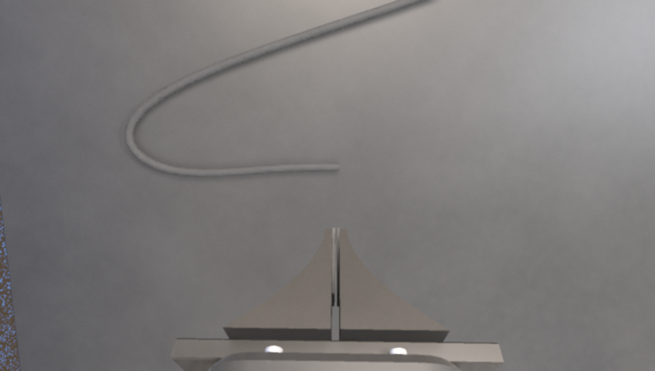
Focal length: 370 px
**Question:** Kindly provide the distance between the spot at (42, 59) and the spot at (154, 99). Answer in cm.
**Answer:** 8 centimetres

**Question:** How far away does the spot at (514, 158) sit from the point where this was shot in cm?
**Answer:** 31.2 centimetres

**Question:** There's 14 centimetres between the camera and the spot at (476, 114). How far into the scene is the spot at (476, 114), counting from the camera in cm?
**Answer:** 14 centimetres

